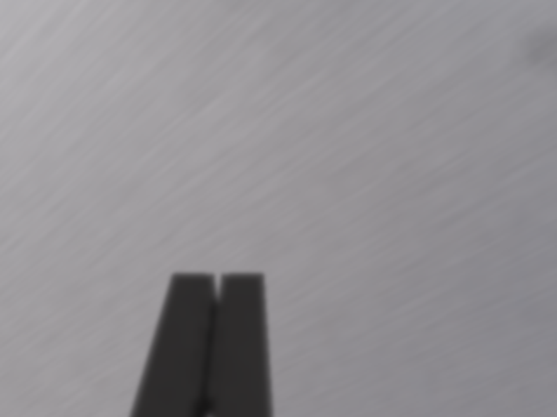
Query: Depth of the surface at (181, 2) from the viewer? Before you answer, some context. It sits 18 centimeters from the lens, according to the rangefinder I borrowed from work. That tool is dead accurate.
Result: The surface at (181, 2) is at a depth of 18 centimeters.
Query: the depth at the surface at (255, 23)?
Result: Measured from the camera, the surface at (255, 23) is 18.5 centimeters away.
